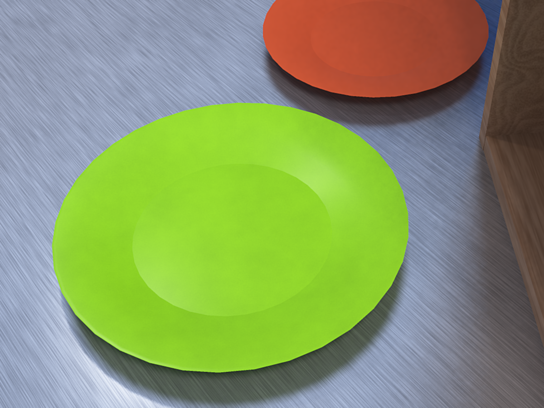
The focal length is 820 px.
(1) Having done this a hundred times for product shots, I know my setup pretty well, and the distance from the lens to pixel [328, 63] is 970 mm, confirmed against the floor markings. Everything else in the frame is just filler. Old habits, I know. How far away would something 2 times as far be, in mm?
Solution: 1940 mm
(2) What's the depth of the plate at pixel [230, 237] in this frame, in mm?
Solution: 794 mm
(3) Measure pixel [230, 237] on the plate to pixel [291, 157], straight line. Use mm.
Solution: 120 mm
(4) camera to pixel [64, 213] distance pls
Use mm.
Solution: 797 mm
